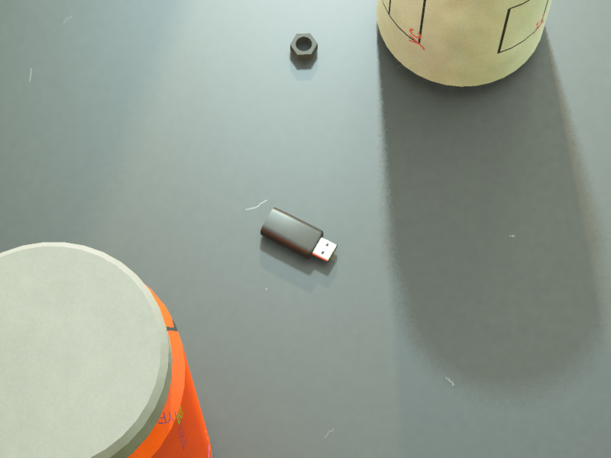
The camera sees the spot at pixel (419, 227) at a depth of 547 millimeters.
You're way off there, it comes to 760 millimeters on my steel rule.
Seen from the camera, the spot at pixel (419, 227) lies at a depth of 760 millimeters.
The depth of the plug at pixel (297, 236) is 747 millimeters.
